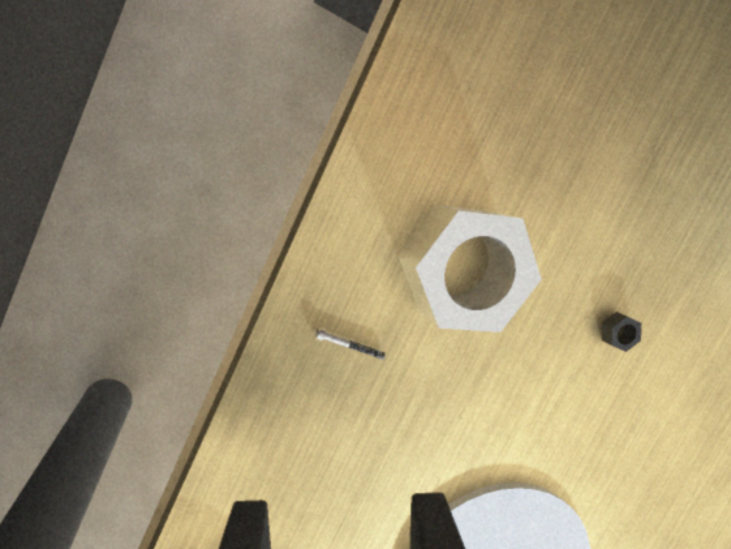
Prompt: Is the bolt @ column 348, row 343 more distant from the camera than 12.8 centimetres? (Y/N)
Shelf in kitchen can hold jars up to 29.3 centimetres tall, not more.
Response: Y.

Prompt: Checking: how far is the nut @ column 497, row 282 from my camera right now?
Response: Somewhere near 18.8 centimetres.

